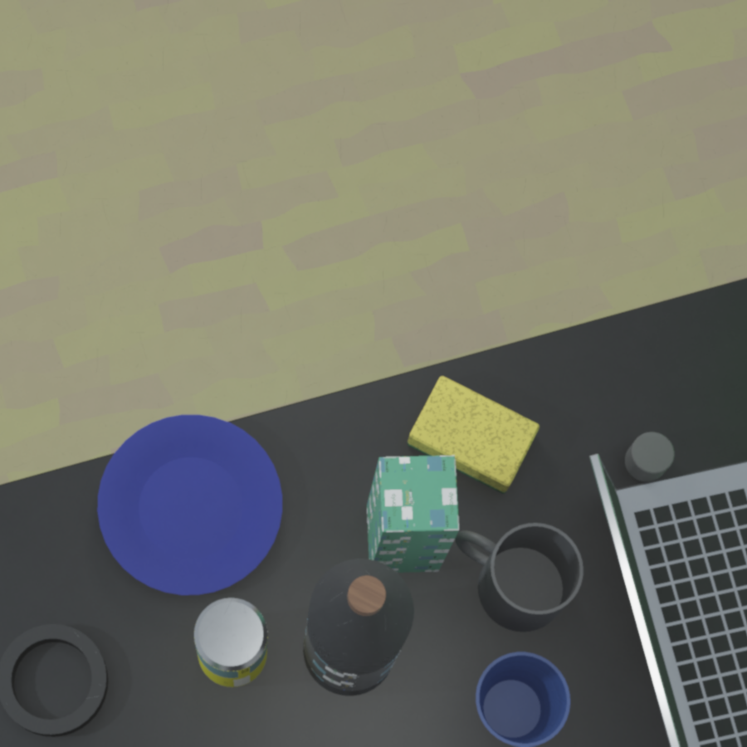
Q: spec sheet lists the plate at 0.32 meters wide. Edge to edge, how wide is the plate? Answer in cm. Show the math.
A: Physical size ~ 32.0 cm, as given
So the width is 32.0 cm.
